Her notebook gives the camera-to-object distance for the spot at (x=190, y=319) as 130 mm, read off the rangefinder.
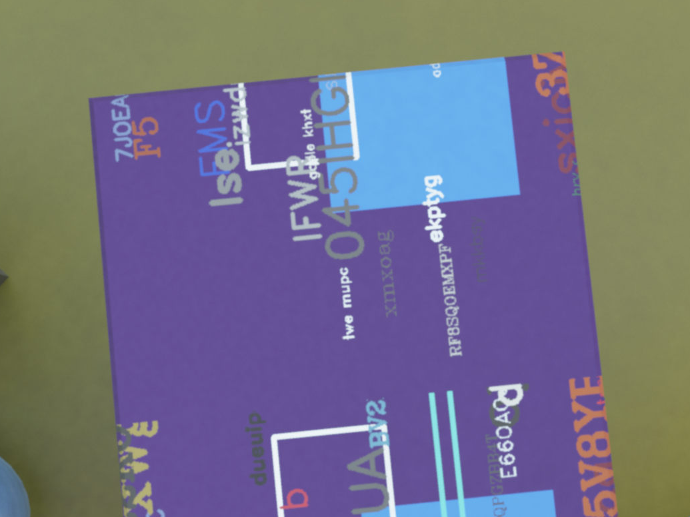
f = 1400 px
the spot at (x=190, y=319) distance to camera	130 mm
